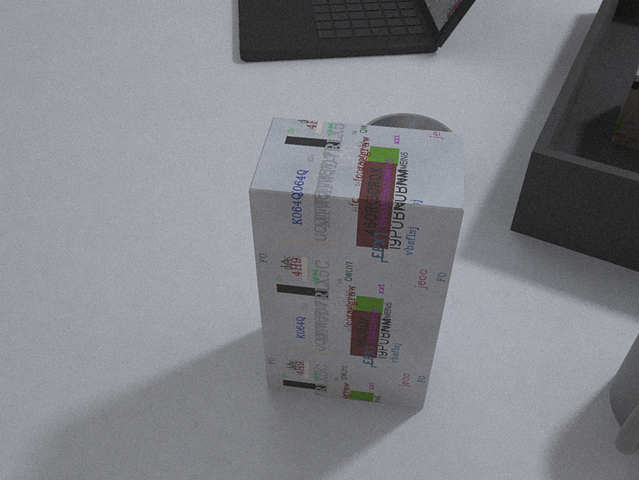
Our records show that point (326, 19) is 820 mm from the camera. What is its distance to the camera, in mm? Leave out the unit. 820
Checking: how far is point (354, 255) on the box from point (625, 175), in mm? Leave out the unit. 257
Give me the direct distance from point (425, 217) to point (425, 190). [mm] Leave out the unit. 14
